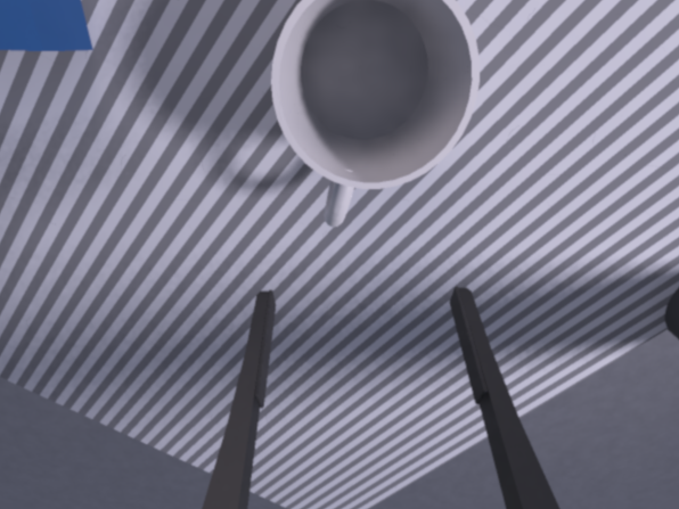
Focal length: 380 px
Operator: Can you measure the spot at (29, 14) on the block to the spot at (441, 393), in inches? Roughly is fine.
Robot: 16 in
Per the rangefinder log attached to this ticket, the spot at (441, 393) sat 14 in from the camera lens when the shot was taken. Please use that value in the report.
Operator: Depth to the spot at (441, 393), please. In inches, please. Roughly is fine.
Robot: 14 in
